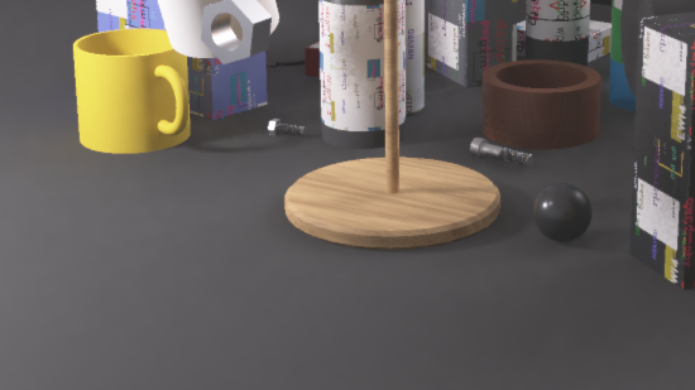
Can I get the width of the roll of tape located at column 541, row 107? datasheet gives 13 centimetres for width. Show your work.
True size ≈ 13.0 cm (given)
So the width is 13.0 cm.
